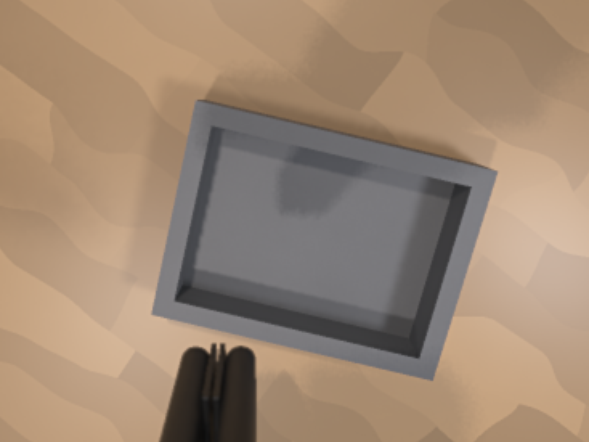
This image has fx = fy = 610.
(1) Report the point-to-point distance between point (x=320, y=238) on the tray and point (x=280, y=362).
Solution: About 51 mm
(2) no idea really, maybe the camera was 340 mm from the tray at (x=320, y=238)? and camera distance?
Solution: About 218 mm
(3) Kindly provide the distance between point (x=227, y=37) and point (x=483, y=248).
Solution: About 116 mm
